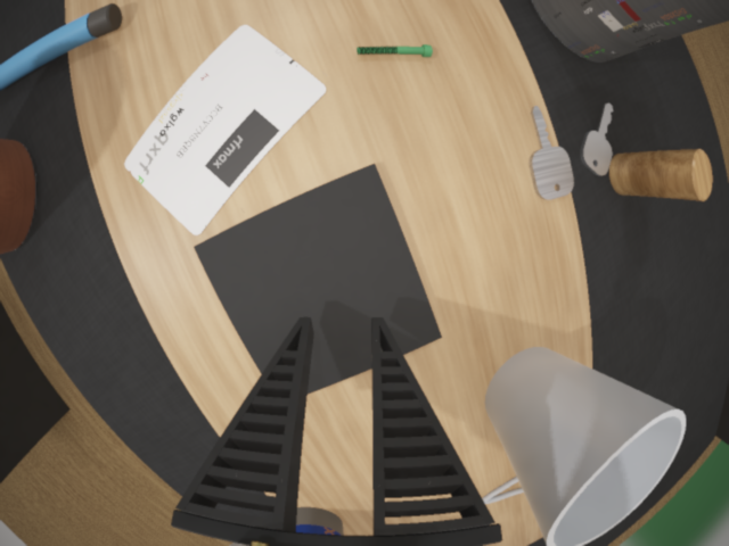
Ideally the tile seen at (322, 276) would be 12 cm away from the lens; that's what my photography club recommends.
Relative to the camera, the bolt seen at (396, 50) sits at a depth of 12 cm.
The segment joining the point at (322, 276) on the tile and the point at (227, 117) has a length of 8 cm.
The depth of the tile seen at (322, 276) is 14 cm.
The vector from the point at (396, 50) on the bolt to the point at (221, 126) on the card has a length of 8 cm.
